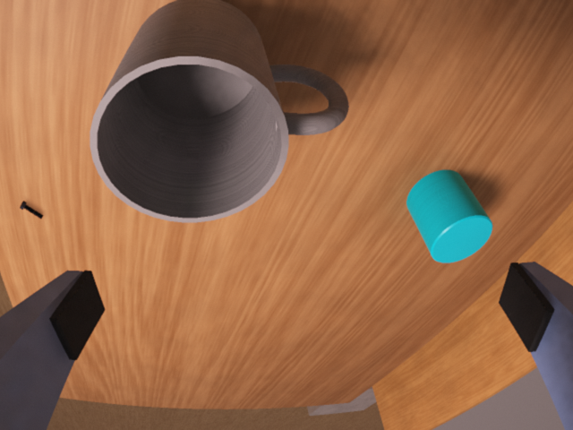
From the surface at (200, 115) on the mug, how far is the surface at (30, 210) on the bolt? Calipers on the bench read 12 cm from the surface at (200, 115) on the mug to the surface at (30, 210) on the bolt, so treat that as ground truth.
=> 12 cm.
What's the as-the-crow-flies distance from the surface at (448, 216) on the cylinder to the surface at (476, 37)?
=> Approx. 9.9 cm.
